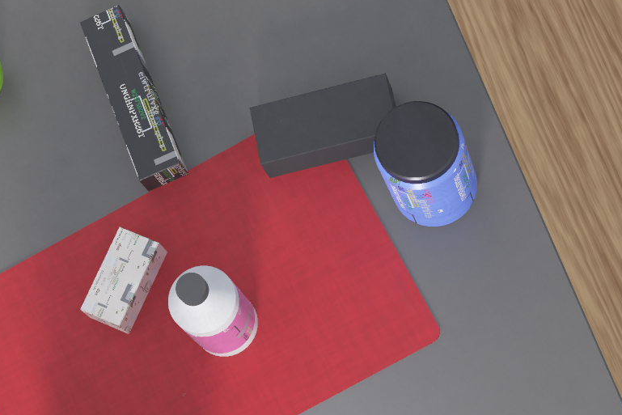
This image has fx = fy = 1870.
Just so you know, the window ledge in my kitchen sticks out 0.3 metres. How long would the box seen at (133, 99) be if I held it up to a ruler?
0.21 metres

